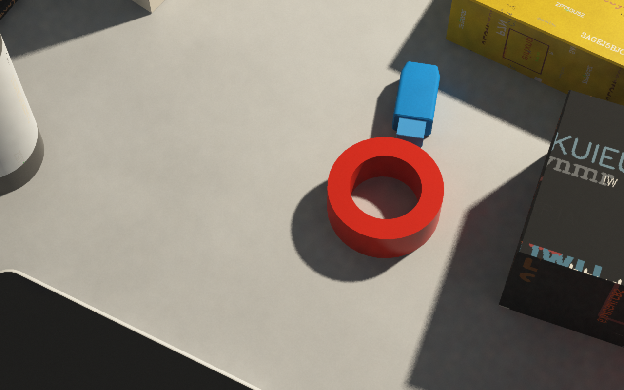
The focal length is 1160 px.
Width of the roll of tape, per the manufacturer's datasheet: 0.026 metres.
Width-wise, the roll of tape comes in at 0.026 metres.
